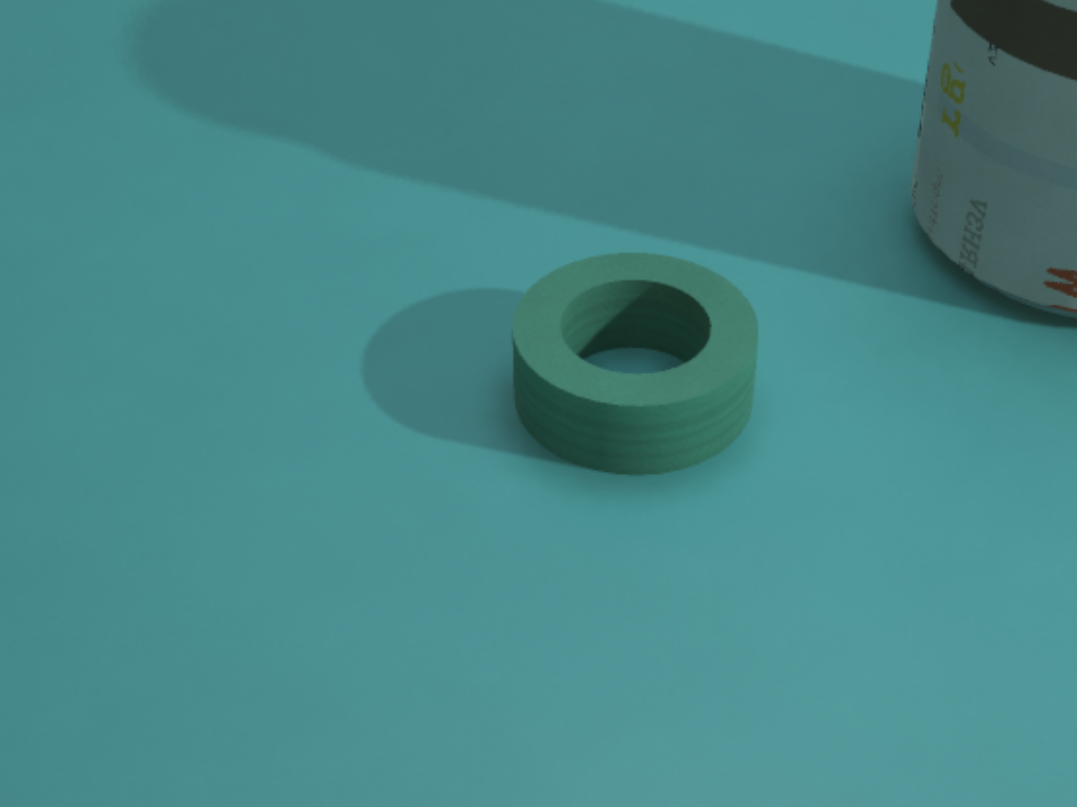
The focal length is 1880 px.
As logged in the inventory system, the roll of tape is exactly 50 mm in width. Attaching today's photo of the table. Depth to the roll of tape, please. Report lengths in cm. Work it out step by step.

True span ≈ 5.0 cm (given)
Opposite edges: (514, 363), (755, 363)
Span in the image = 755 - 514 = 241 px
Depth = focal length × true span / span in the image = 1880 × 5.0 / 241 = 39.0 cm
